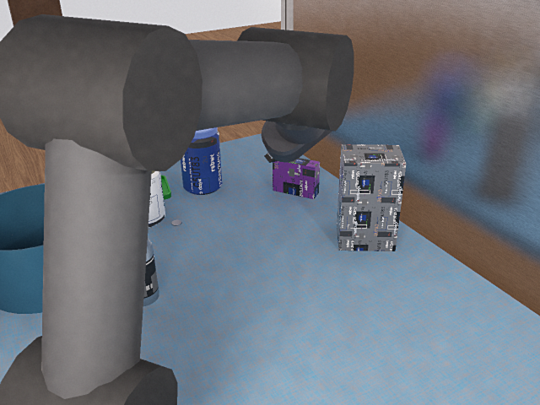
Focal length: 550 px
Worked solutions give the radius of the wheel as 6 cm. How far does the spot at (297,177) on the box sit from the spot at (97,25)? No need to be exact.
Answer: About 76 cm.
